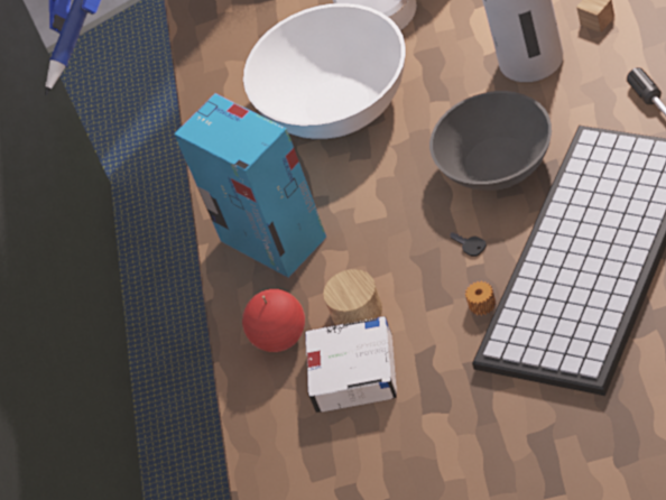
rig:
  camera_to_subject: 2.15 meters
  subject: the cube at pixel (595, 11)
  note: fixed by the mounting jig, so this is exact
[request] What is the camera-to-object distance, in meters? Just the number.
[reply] 2.15
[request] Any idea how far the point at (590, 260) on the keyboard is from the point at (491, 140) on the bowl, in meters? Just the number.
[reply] 0.19
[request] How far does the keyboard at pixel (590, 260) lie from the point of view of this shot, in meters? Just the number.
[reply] 1.97
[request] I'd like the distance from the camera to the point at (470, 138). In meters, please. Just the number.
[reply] 2.1
